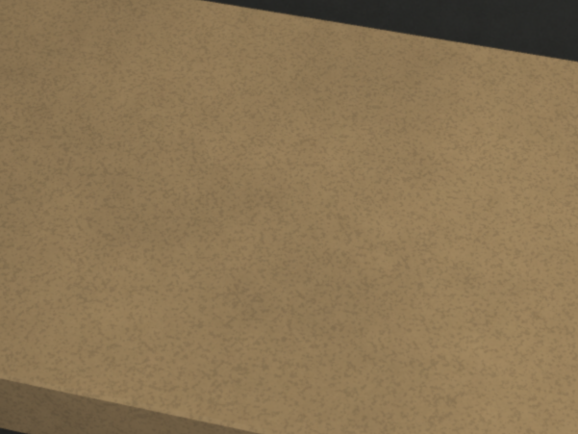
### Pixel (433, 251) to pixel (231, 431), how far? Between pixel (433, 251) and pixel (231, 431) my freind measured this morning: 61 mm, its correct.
61 mm.

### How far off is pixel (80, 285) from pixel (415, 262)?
70 mm.

